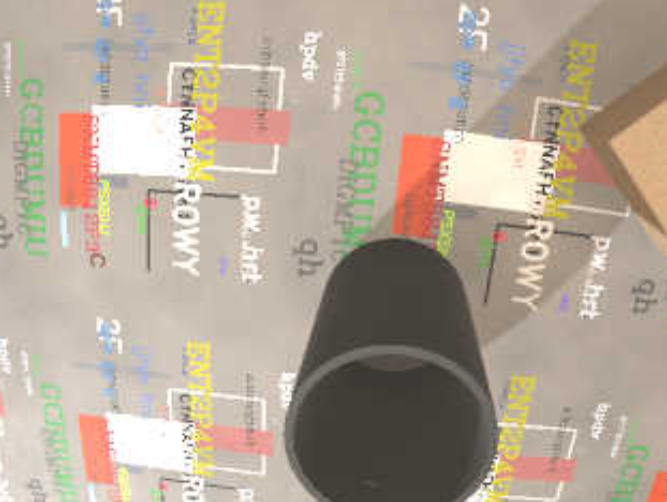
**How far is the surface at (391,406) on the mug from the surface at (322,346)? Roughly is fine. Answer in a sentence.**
Between the surface at (391,406) on the mug and the surface at (322,346), the distance is 9 cm.

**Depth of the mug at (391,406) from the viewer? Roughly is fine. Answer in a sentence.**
The distance between the lens and the mug at (391,406) is 28 cm.

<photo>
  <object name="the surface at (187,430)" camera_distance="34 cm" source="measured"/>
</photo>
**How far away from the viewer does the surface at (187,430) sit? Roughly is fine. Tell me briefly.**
The surface at (187,430) is at a depth of 34 cm.

